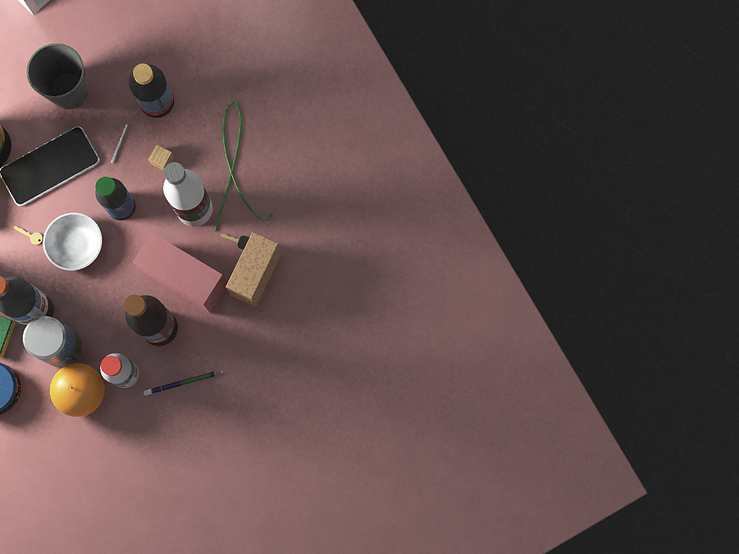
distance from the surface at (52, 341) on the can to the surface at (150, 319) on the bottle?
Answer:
About 0.16 m.
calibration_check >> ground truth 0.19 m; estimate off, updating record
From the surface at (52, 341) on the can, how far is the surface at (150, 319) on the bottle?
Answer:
Straight line: 0.19 m.
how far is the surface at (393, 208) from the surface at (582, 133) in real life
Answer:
I get 1.04 m.
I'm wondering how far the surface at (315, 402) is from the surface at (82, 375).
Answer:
I get 0.42 m.
